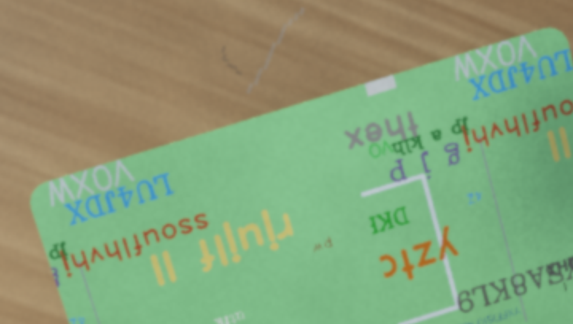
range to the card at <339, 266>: 5in
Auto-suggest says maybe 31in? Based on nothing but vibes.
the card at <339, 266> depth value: 5in
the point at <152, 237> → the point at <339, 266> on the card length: 1in
